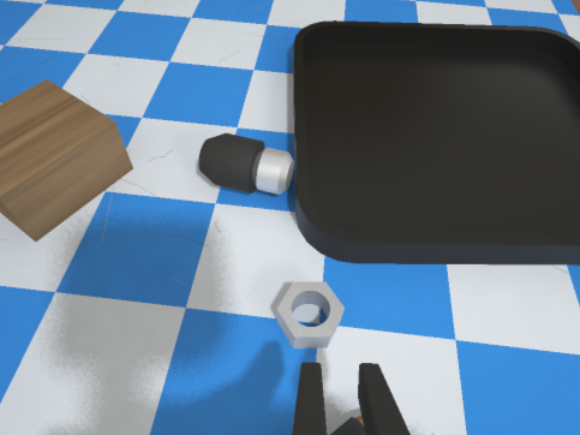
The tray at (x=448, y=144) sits 0.197 meters from the camera.
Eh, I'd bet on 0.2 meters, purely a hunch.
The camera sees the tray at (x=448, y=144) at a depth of 0.197 meters.
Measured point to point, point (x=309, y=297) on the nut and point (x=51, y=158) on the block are 0.104 meters apart.
